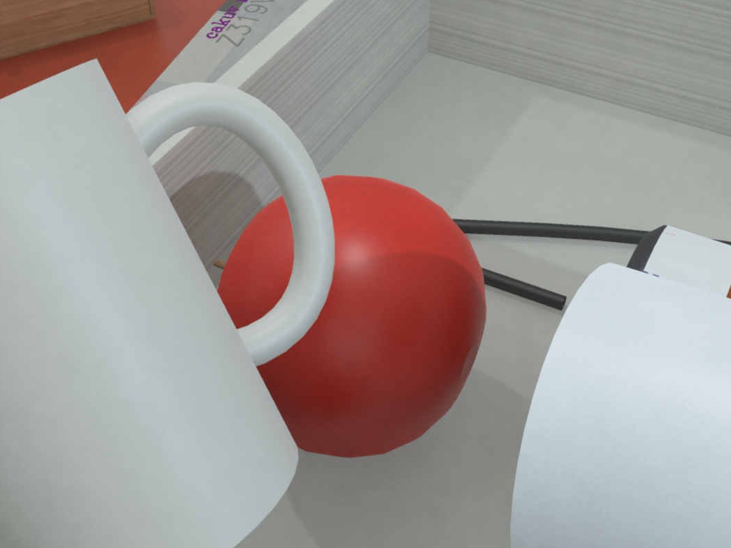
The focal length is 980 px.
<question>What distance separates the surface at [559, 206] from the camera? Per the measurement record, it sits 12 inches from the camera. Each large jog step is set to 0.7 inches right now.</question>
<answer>12 inches</answer>
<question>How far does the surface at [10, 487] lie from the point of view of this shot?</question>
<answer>5.6 inches</answer>
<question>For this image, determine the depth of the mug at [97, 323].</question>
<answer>5.5 inches</answer>
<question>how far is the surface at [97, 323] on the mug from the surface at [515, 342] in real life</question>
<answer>5.8 inches</answer>
